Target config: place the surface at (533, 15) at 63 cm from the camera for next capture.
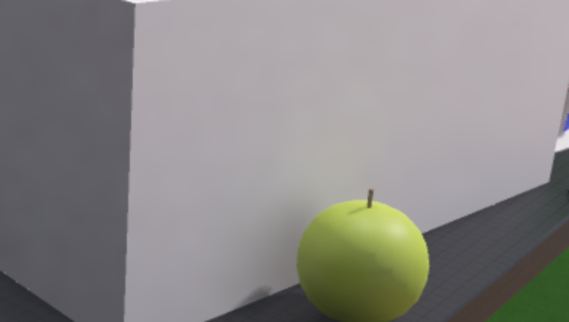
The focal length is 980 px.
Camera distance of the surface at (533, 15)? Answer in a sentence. The camera is separated from the surface at (533, 15) by 65.6 cm.
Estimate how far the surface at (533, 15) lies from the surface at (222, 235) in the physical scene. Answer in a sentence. The vector from the surface at (222, 235) to the surface at (533, 15) has a length of 28.3 cm.
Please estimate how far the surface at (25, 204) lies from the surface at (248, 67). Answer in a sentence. The 3D distance between the surface at (25, 204) and the surface at (248, 67) comes to 13.8 cm.
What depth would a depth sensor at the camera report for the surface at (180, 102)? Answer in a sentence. Seen from the camera, the surface at (180, 102) lies at a depth of 44.3 cm.
